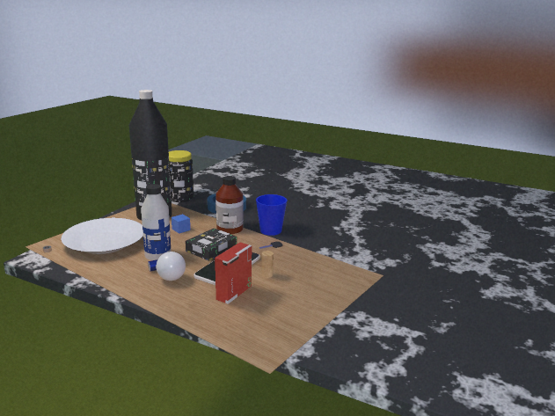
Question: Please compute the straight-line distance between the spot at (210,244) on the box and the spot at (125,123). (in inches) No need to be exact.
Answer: 191 inches

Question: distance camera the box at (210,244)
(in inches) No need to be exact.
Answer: 45 inches

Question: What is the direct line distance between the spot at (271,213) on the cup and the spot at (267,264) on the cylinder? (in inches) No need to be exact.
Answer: 8 inches

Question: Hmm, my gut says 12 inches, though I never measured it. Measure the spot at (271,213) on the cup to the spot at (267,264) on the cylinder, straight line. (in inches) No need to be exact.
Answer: 8 inches

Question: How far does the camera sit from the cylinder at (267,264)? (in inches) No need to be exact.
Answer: 41 inches

